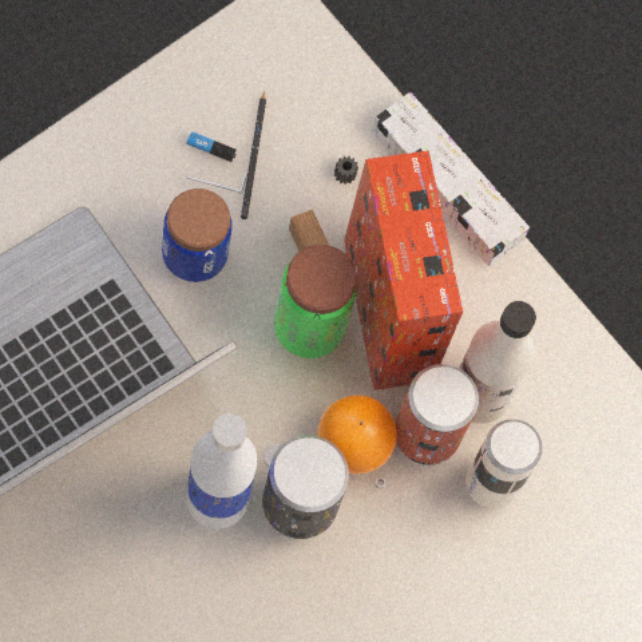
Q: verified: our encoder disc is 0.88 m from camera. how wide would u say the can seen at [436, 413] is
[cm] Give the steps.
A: Distance from the camera ≈ 218.7 cm
Opposite edges: (405, 399), (466, 429)
Size in the image = √((466 - 405)² + (429 - 399)²) = 68 px
Focal length ≈ 2350 px
Real size = distance from the camera · size in the image / focal length = 218.7 · 68 / 2350 = 6.3 cm
